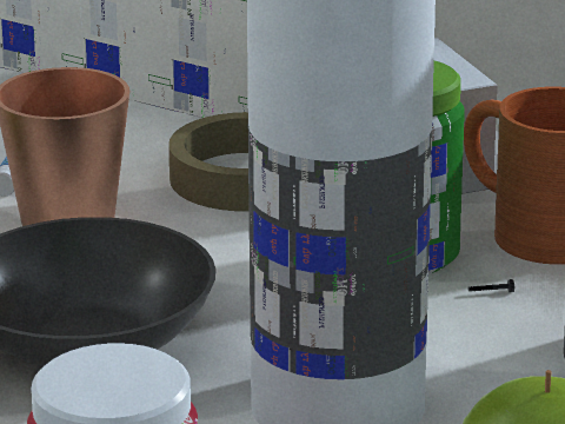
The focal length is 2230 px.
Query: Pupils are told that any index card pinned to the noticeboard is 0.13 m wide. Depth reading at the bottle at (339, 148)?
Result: roughly 1.022 m
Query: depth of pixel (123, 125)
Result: roughly 1.288 m
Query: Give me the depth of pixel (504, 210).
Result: roughly 1.277 m
